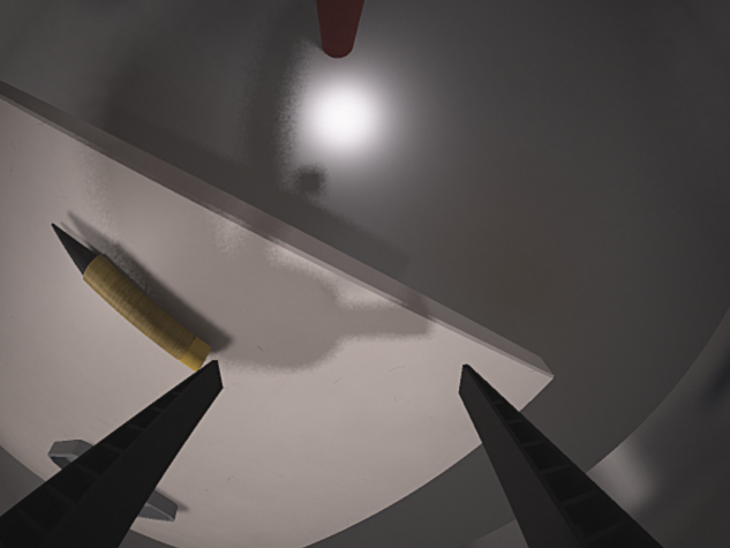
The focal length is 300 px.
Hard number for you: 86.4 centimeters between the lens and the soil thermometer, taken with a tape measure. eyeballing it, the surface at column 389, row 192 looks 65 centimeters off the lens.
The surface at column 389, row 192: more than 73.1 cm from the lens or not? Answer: yes
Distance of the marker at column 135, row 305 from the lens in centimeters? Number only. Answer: 12.9
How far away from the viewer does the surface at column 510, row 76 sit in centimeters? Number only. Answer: 76.3
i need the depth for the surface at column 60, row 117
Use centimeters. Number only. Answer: 10
